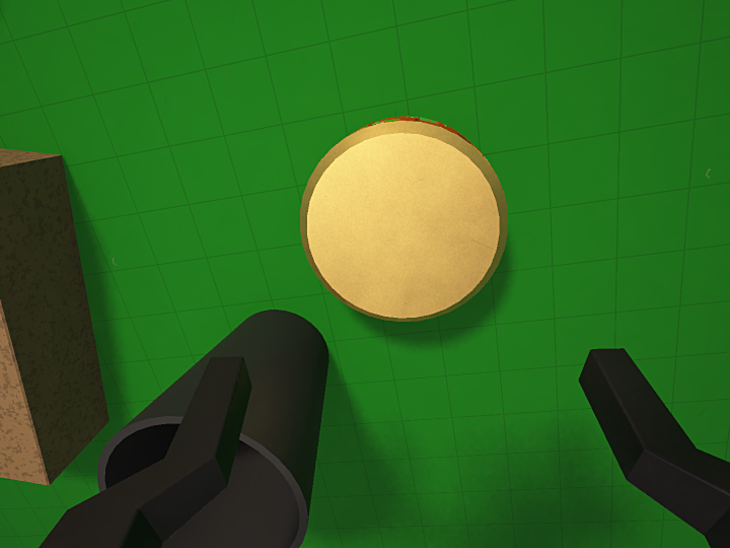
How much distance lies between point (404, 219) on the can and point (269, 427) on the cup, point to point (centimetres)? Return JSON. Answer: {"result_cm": 9.2}
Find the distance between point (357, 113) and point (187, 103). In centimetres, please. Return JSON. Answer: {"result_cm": 7.9}
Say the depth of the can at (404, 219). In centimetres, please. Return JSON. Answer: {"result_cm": 17.8}
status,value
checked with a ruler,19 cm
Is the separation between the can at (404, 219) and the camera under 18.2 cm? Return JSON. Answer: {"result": false}
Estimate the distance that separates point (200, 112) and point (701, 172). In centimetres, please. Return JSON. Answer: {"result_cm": 23.6}
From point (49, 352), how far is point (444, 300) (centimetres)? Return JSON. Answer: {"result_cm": 21.4}
